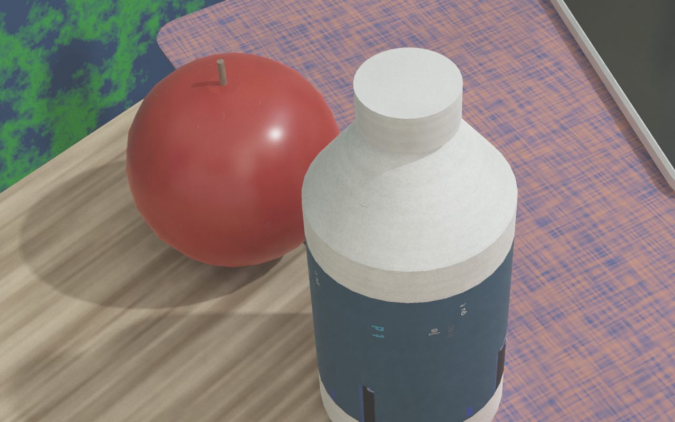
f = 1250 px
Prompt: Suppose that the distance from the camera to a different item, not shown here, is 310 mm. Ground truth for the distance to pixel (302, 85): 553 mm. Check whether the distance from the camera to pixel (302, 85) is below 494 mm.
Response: no

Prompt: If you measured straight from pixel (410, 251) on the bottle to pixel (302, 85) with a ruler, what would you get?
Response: It comes to 151 mm.

